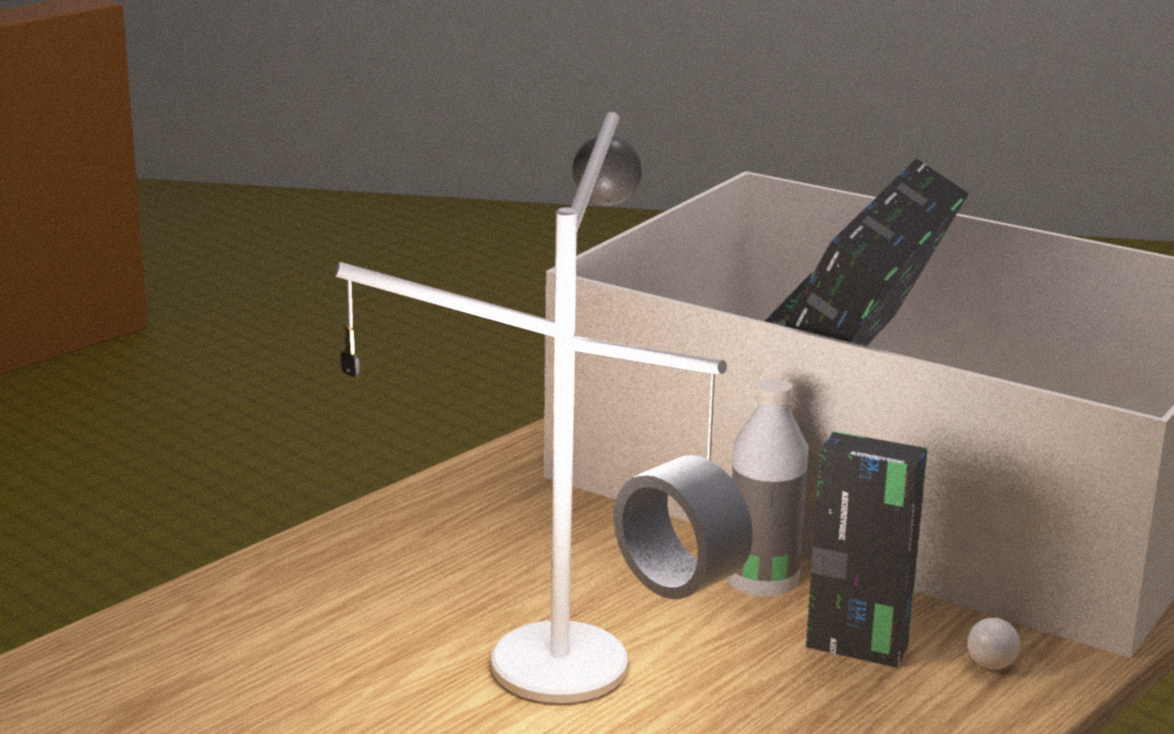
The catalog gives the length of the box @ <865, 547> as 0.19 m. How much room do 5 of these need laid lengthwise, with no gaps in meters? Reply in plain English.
It works out to 0.95 m.
